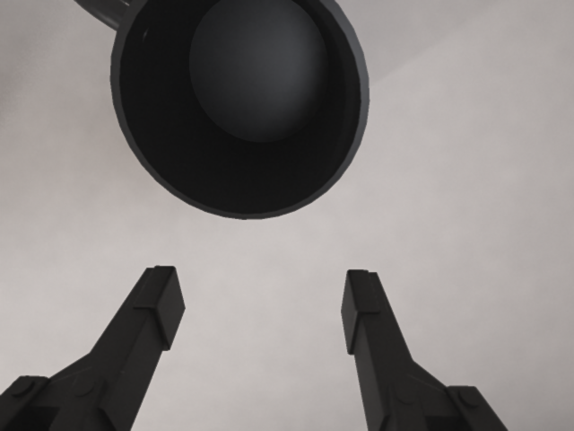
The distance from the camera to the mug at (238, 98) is 198 millimeters.
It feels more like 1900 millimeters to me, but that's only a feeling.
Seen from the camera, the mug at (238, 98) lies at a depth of 198 millimeters.
